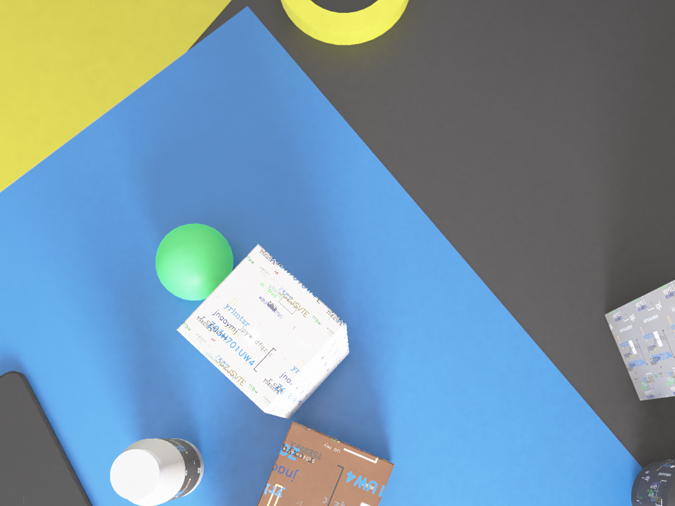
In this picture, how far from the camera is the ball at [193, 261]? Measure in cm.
68.8 cm.

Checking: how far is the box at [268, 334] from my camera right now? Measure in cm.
54.1 cm.

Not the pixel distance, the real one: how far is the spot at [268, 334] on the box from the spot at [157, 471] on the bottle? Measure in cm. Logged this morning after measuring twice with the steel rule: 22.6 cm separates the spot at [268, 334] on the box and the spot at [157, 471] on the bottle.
22.6 cm.

